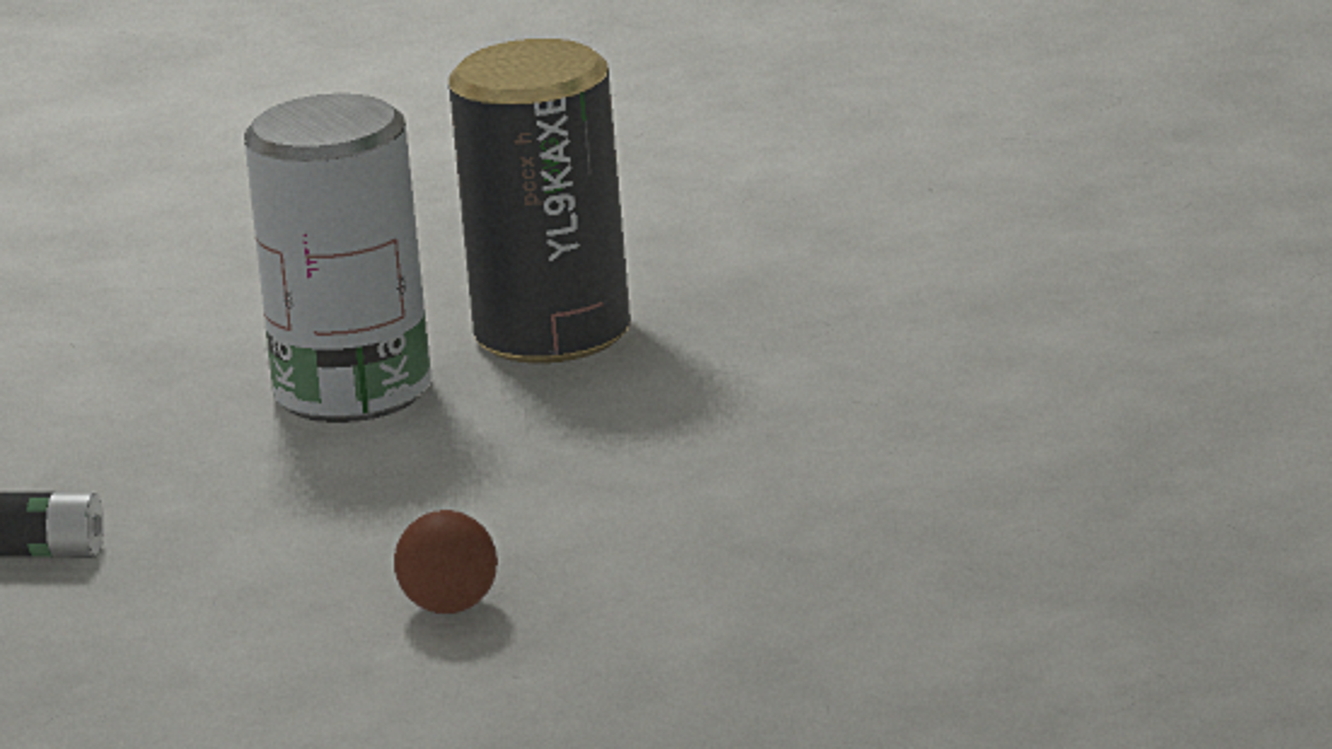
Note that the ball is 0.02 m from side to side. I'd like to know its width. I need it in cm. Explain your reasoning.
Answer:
True size: about 2.0 cm (your figure)
So the width is 2.0 cm.
